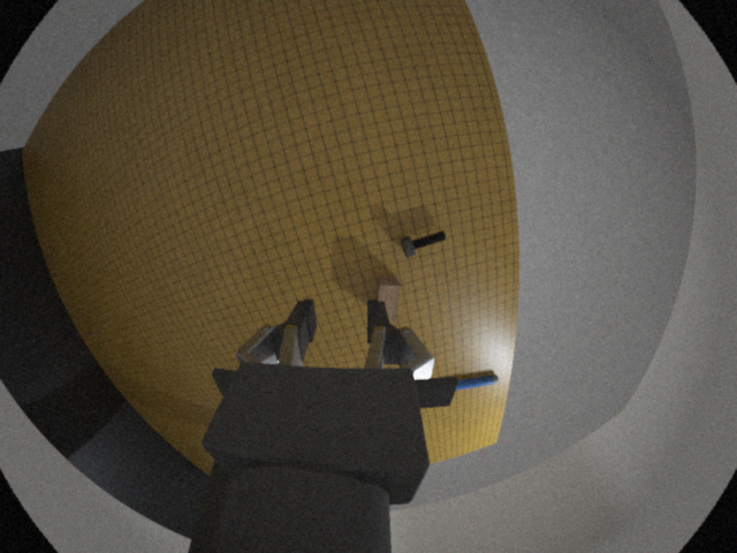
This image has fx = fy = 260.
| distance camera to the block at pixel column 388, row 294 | 29 centimetres |
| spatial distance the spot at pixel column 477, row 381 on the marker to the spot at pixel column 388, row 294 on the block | 25 centimetres |
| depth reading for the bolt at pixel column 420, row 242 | 28 centimetres |
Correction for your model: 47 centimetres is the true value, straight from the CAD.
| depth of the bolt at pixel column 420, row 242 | 47 centimetres |
